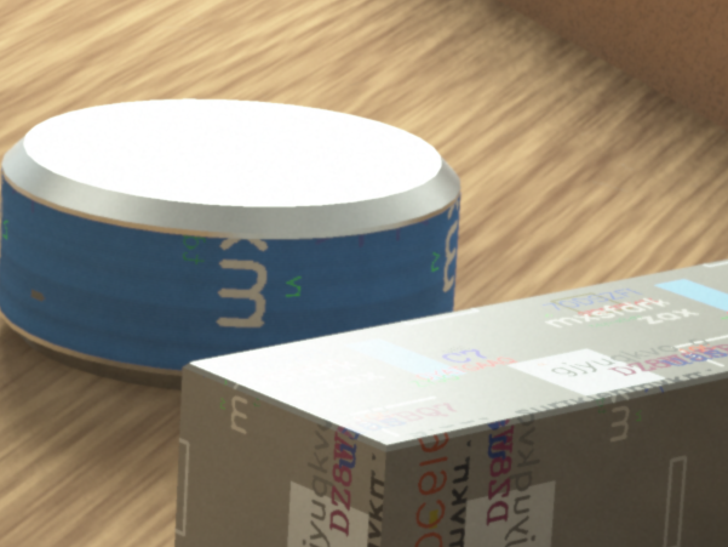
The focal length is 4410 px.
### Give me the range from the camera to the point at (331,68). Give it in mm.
About 1038 millimeters.

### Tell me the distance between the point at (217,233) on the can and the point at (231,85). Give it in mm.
About 241 millimeters.

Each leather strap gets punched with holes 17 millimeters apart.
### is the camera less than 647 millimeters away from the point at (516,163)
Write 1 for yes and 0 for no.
0

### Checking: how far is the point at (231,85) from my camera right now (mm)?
About 1016 millimeters.

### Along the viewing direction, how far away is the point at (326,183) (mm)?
About 798 millimeters.

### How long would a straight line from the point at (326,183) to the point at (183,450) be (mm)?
About 115 millimeters.

